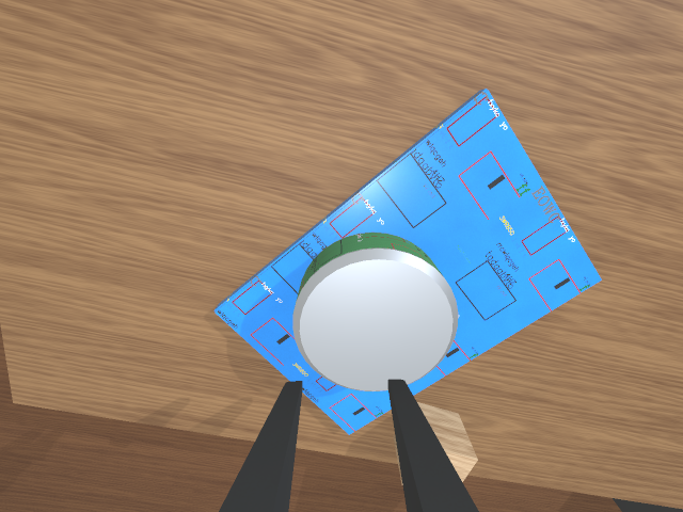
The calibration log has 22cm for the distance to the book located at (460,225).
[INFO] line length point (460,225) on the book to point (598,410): 23cm
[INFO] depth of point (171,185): 22cm
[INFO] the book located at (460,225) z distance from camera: 22cm
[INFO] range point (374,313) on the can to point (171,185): 16cm
